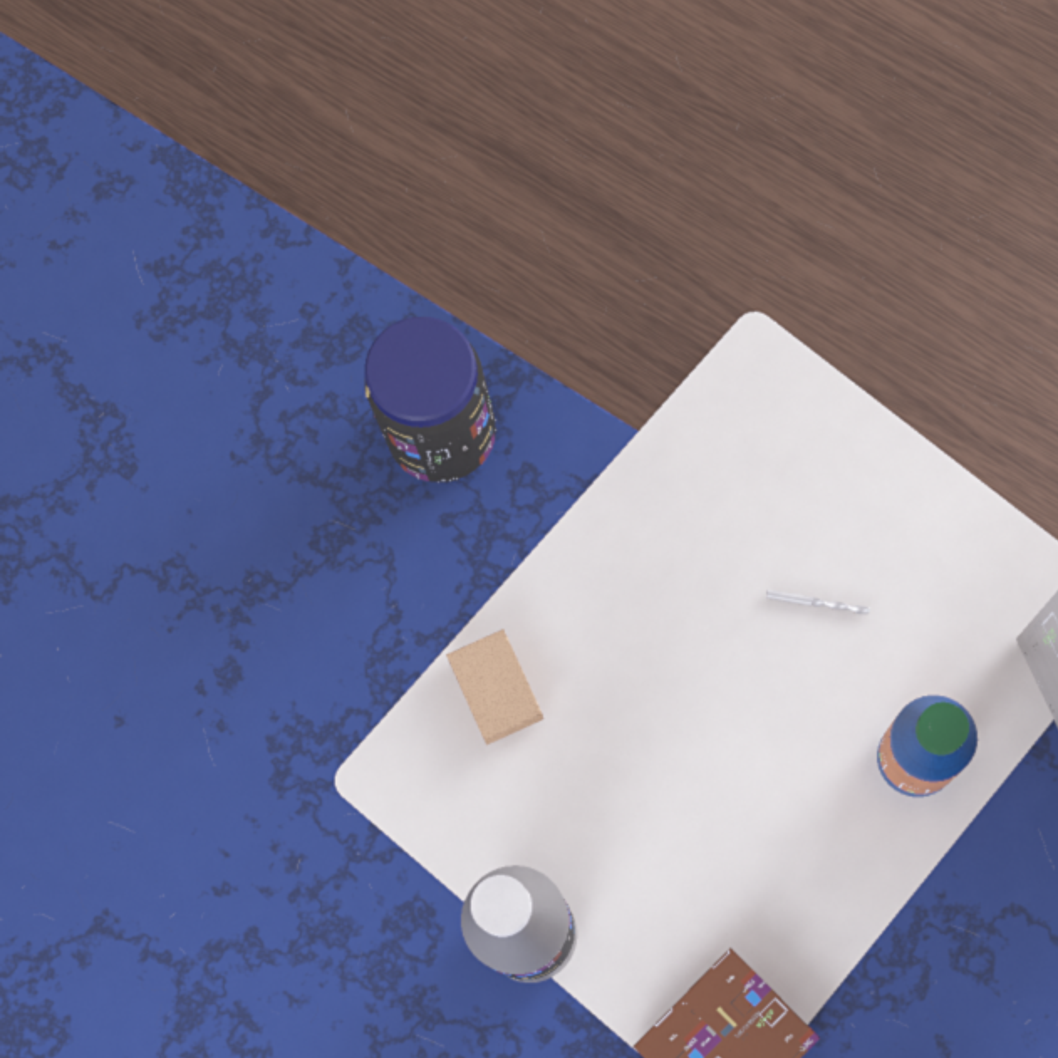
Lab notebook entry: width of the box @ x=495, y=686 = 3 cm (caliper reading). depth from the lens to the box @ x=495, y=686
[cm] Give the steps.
Actual span = 3.0 cm (as stated)
Opposite edges: (467, 699), (524, 673)
Span in pixels = √((524 - 467)² + (699 - 673)²) = 63 px
Focal length ≈ 1760 px
Distance = focal length · actual span / span in pixels = 1760 · 3.0 / 63 = 83.8 cm
